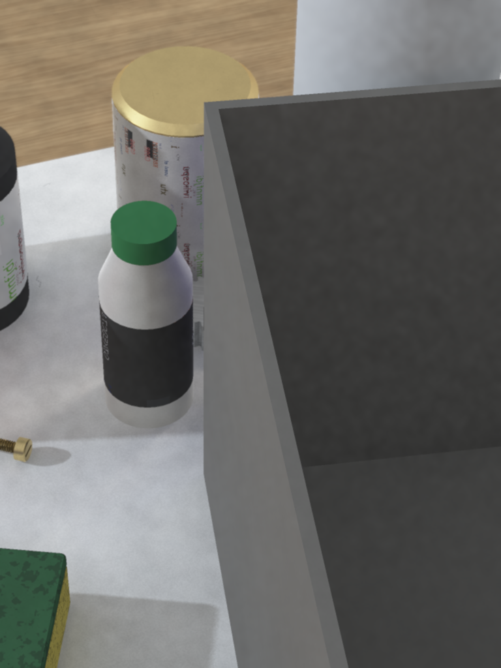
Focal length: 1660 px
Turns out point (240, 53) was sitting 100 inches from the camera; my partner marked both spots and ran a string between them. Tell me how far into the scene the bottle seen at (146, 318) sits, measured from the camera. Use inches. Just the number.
36.5

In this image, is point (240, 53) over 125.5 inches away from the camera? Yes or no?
No.

